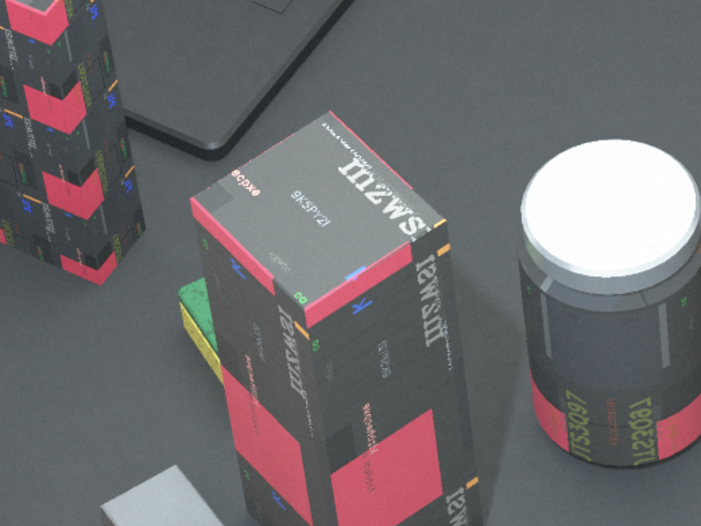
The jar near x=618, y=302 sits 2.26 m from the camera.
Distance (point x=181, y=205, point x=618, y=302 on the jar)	0.32 m
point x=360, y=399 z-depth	2.2 m
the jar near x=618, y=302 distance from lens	2.26 m
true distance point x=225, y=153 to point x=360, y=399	0.33 m
